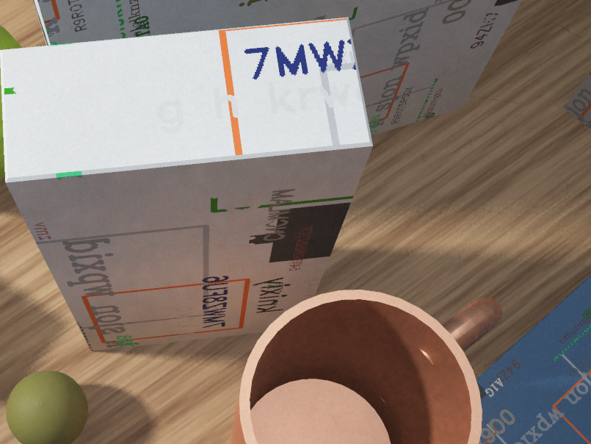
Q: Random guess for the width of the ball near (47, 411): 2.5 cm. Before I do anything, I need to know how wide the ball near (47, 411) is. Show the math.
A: Depth ≈ 33.5 cm
Edges: (17, 439), (76, 381)
Apparent size = √((76 − 17)² + (439 − 381)²) = 83 px
Focal length ≈ 870 px
Real size = depth × apparent size / focal length = 33.5 × 83 / 870 = 3.2 cm
